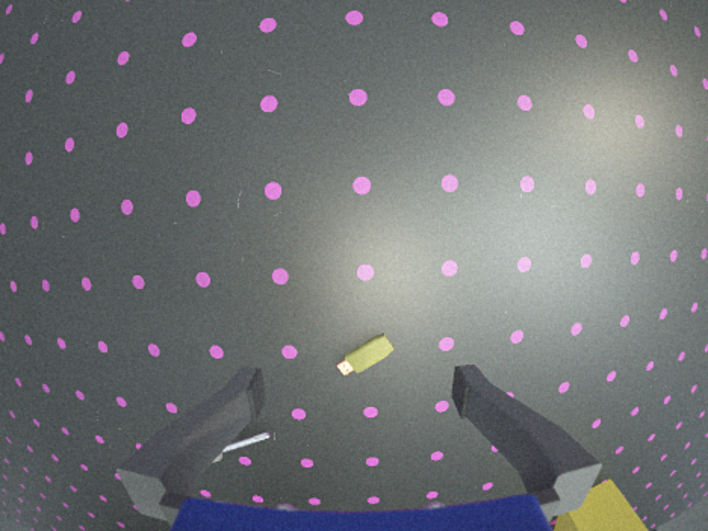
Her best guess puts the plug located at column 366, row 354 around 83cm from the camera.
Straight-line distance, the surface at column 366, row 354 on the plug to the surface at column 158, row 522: 28.6cm.
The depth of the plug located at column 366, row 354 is 19.1cm.
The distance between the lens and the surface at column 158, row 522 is 24.7cm.
